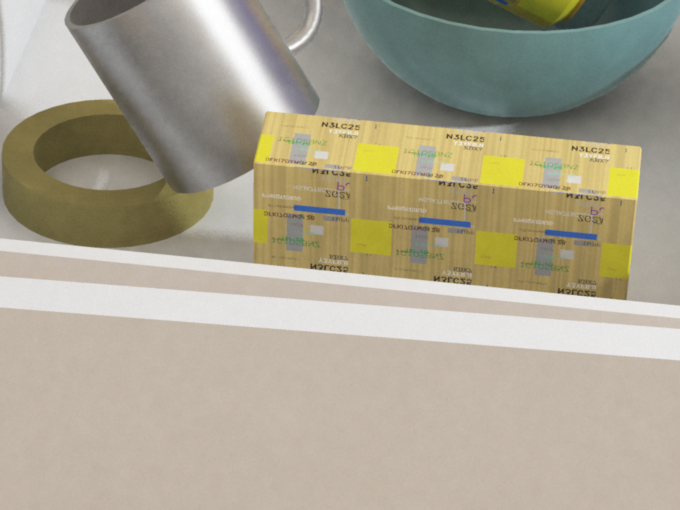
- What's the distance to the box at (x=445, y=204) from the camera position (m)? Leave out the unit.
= 1.441
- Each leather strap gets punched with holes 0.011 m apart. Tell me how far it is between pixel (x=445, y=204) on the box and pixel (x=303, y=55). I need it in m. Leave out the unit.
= 0.299
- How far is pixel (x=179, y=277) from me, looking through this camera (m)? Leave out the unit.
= 1.397
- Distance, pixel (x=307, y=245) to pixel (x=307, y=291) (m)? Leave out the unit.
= 0.078
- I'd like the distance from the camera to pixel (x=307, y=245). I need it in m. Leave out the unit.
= 1.468
